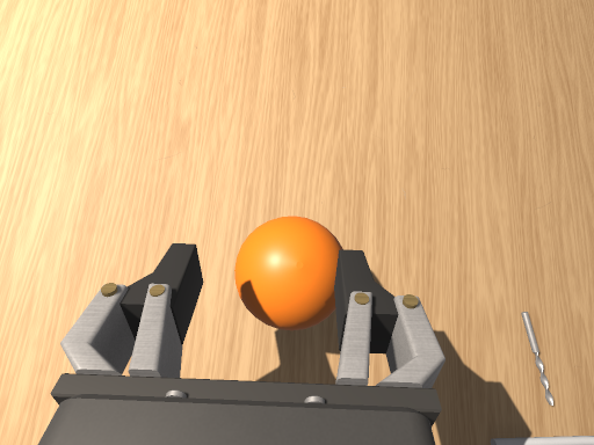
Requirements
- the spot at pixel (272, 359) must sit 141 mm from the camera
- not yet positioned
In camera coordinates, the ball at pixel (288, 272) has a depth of 152 mm.
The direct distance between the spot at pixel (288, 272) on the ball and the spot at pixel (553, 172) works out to 218 mm.
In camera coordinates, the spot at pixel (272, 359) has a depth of 196 mm.
